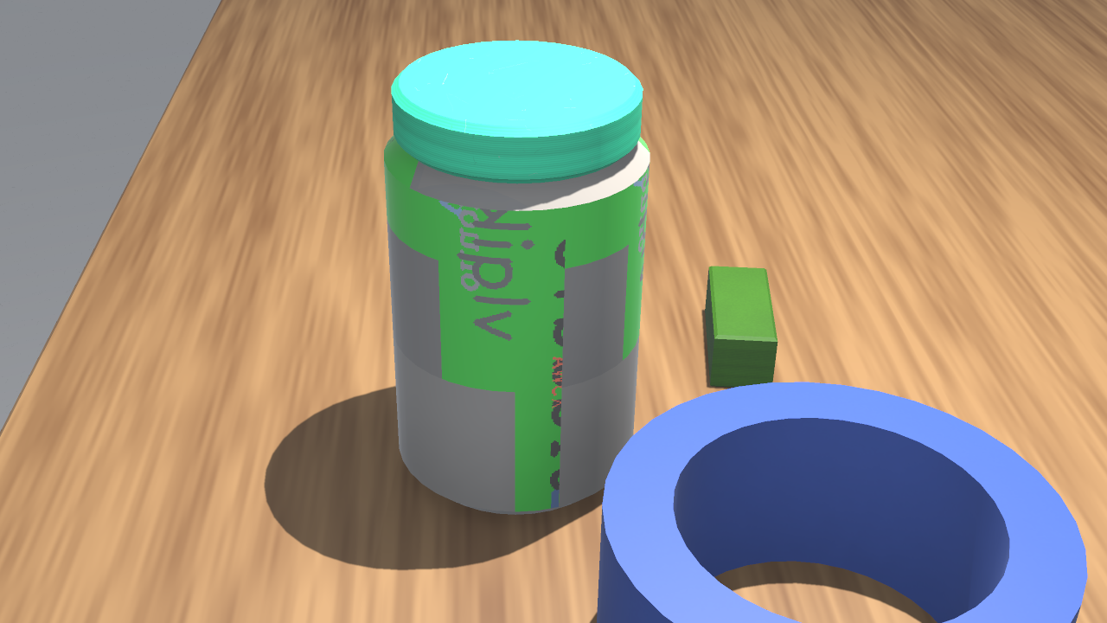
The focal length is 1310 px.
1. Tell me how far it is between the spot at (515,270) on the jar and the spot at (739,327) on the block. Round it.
approximately 12 cm
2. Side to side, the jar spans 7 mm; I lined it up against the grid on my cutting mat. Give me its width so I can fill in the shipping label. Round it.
About 7 cm, going by the photo. Is 7 mm a typo?
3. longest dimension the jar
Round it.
approximately 13 cm
